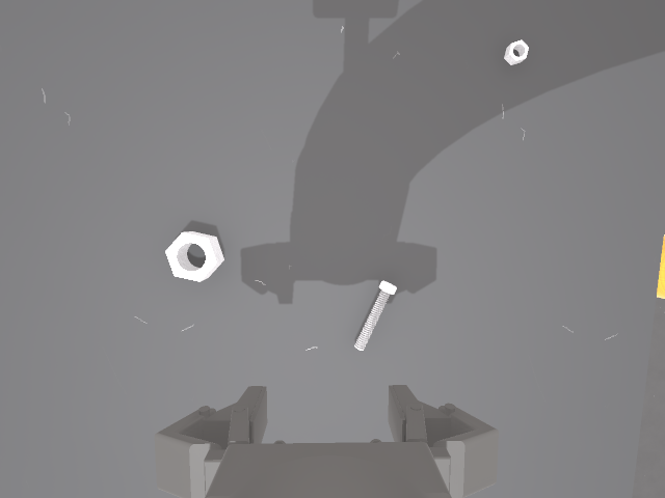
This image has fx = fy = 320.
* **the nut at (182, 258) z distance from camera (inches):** 9
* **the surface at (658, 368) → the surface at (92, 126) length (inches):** 58
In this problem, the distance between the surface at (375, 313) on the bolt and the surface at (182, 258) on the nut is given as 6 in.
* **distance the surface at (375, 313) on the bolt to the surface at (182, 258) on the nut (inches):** 6
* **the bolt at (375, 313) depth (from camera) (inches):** 10
